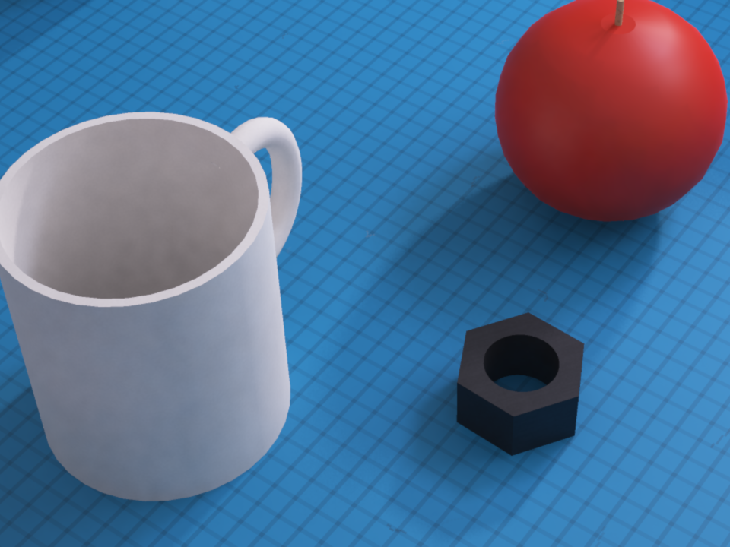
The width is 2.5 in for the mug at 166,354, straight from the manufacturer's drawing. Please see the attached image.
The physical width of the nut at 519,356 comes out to 1.2 in.
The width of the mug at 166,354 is 2.5 in.
